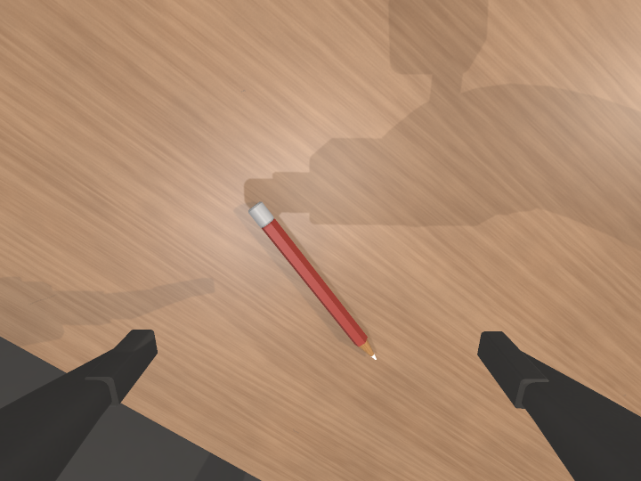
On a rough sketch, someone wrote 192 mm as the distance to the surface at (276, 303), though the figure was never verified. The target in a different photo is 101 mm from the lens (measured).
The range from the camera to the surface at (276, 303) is 212 mm.
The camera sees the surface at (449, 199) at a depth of 191 mm.
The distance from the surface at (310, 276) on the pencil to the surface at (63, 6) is 192 mm.
